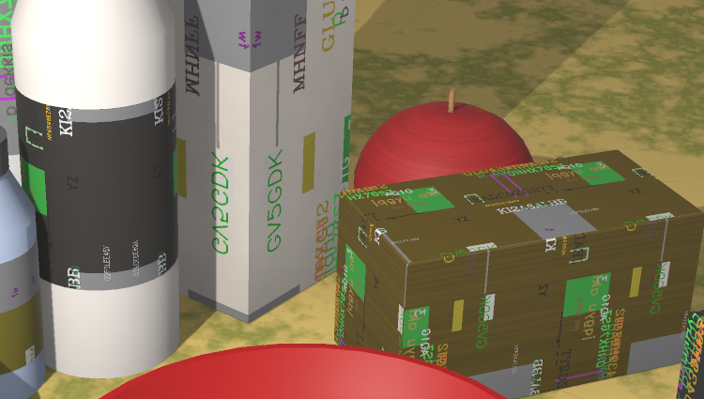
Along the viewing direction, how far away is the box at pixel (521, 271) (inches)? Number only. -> 21.9
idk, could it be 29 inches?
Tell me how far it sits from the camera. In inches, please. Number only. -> 21.9
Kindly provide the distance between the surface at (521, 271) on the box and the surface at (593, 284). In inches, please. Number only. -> 1.4
